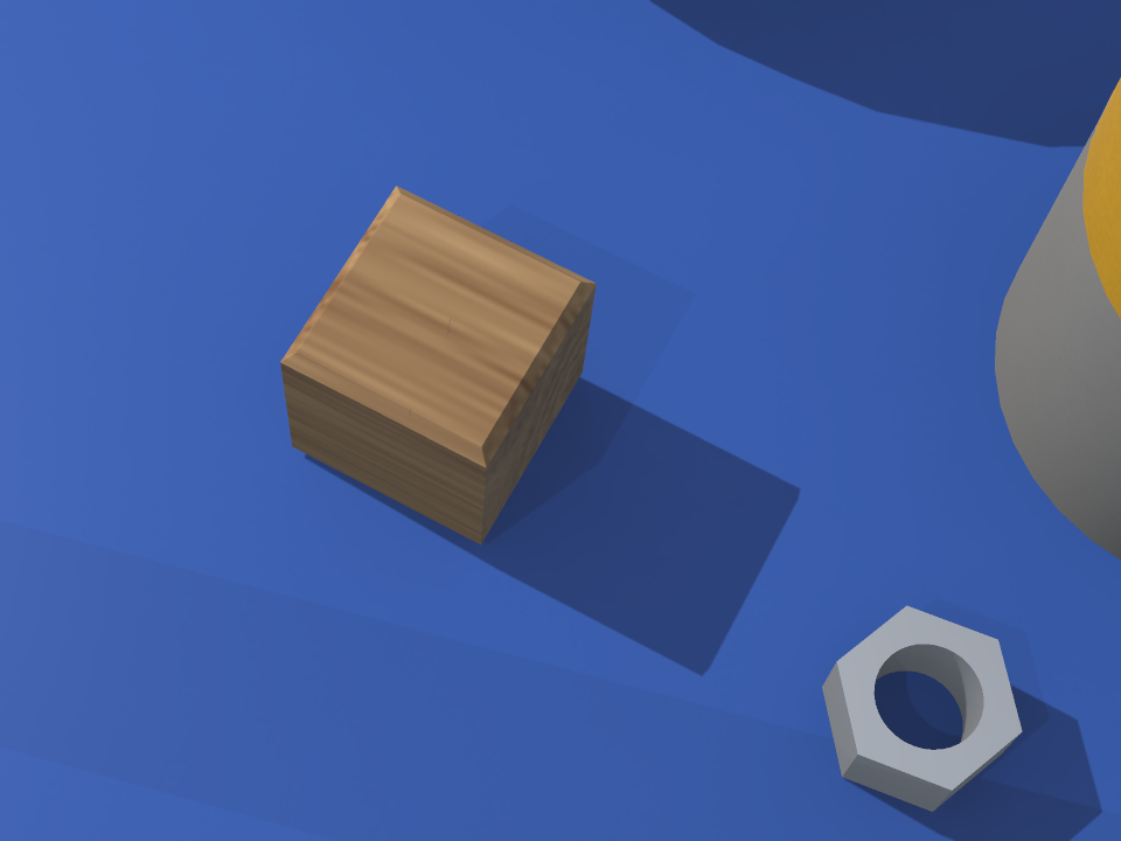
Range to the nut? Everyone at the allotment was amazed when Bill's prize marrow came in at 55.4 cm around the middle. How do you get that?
Physical span: about 2.4 cm
Edges: (841, 773), (998, 641)
Apparent span = sqrt((998 - 841)^2 + (773 - 641)^2) = 205 px
Focal length: about 2100 px
Distance = focal length * physical span / apparent span = 2100 * 2.4 / 205 = 24.6 cm
